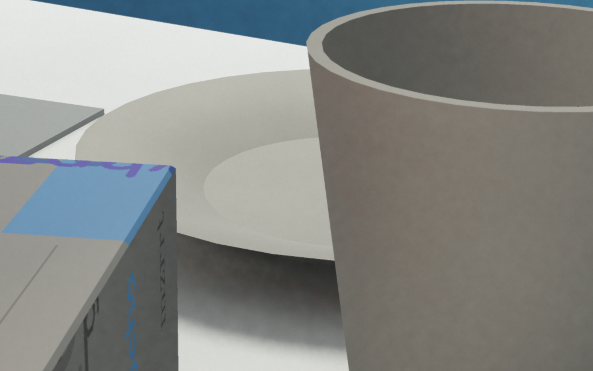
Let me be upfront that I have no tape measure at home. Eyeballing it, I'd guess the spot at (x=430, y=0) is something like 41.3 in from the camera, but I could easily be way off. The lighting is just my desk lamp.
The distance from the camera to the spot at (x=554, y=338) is 10 in.
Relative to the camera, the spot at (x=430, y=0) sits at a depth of 31.3 in.
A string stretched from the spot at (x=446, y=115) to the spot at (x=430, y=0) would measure 22.3 in.
